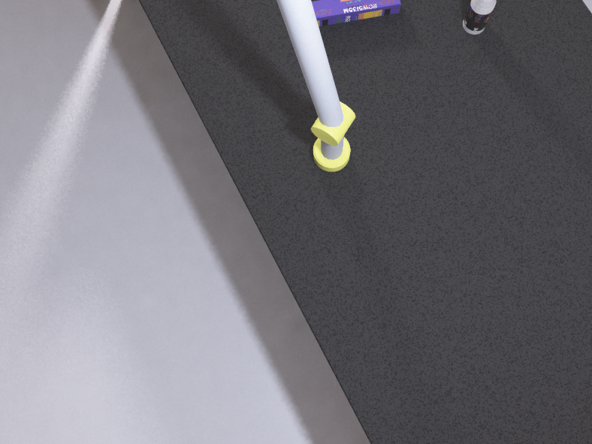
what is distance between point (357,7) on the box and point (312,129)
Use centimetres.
Somewhere around 39.1cm.
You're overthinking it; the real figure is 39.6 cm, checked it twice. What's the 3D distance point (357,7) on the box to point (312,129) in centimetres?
I get 39.6cm.
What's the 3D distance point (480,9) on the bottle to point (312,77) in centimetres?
54.9cm
